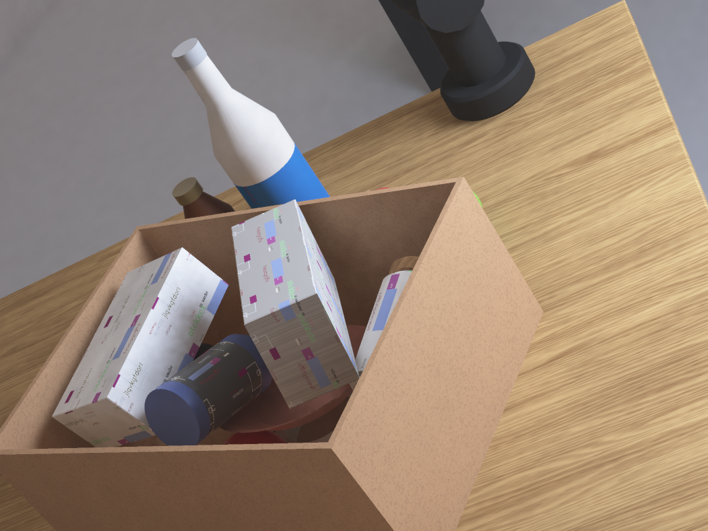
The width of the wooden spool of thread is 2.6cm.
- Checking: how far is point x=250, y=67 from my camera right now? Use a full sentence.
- Relative to the camera, point x=250, y=67 sits at a depth of 400.5cm.
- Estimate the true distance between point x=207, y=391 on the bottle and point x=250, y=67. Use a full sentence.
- In the real scene, point x=207, y=391 on the bottle and point x=250, y=67 are separated by 284.6cm, point to point.
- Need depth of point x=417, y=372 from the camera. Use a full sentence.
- The depth of point x=417, y=372 is 114.5cm.
